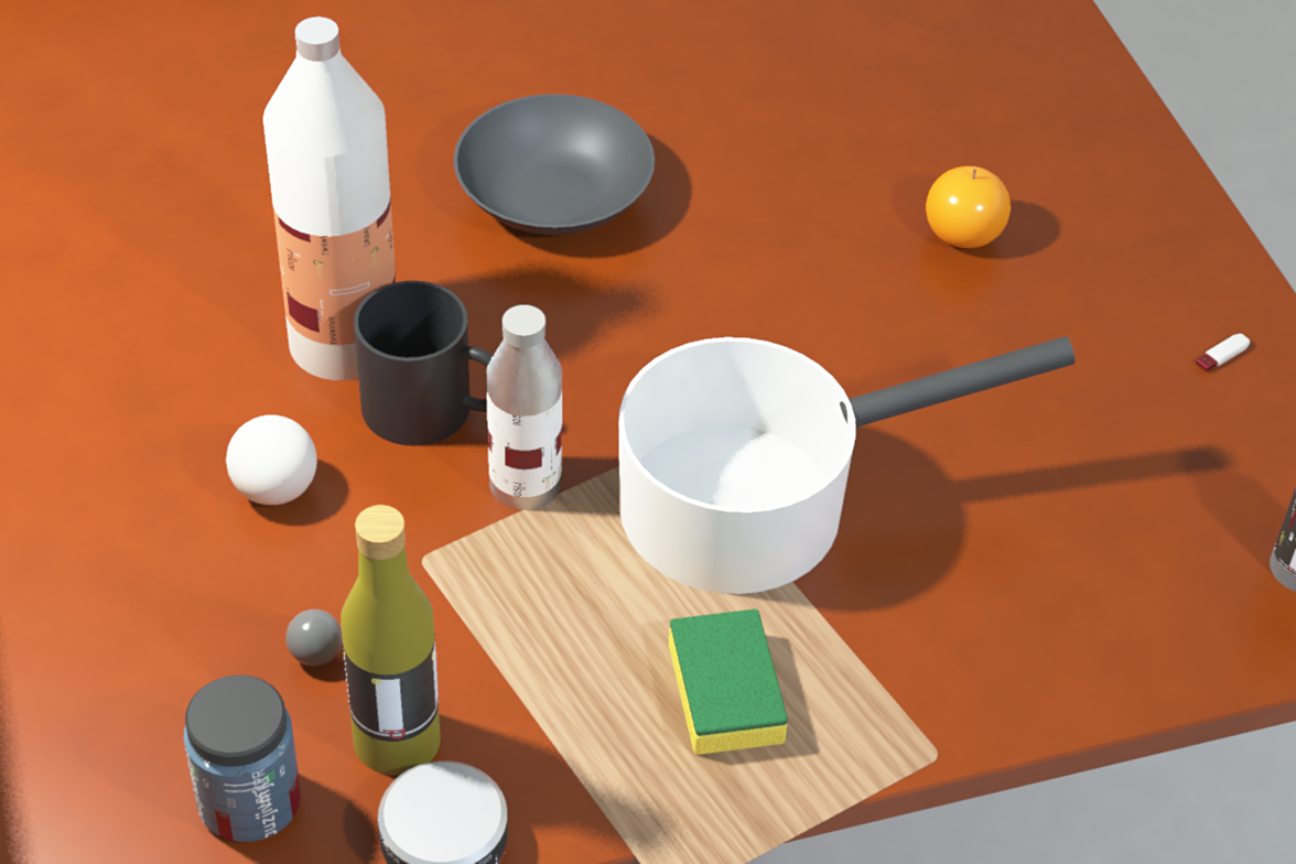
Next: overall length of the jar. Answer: ~0.11 m
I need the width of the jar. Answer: ~0.07 m
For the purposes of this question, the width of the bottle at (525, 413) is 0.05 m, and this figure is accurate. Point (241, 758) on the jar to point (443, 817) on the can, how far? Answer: ~0.13 m
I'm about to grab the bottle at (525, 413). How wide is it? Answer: 0.05 m
